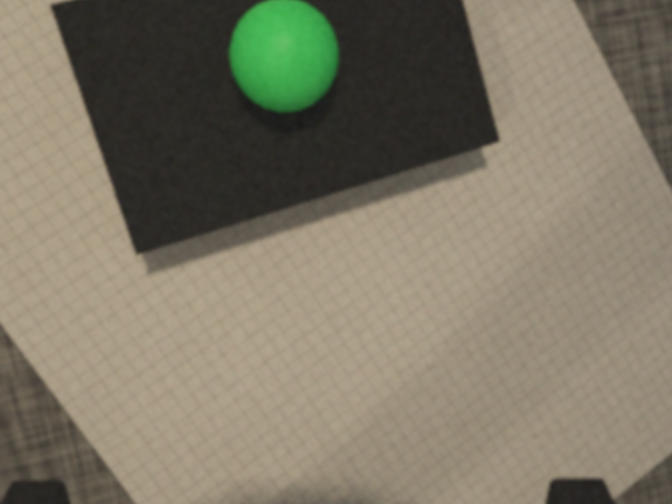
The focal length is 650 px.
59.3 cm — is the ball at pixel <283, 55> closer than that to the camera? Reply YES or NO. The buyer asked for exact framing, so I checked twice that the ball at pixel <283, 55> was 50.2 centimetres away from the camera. YES
